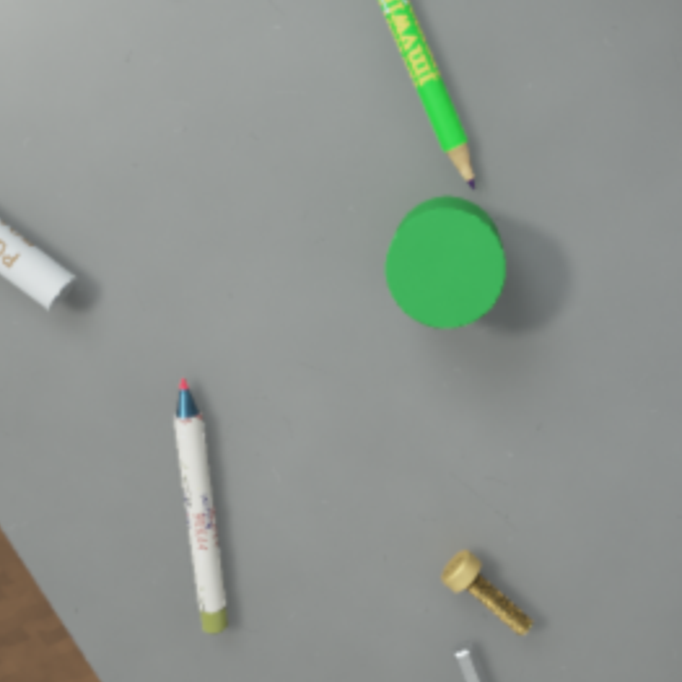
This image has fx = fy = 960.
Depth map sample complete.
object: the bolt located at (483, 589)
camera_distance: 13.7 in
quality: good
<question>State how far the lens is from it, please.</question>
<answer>13.7 in</answer>
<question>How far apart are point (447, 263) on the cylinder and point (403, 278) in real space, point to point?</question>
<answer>0.6 in</answer>
